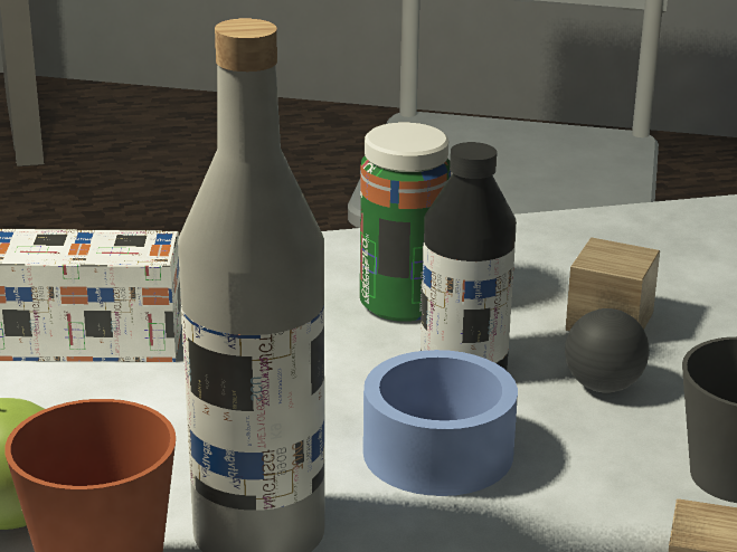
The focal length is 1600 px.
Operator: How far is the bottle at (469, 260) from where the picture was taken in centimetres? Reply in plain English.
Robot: 103.6 centimetres, roughly.
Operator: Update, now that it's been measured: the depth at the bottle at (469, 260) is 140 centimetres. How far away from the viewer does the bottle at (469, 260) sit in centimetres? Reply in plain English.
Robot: The camera is 140 centimetres from the bottle at (469, 260).
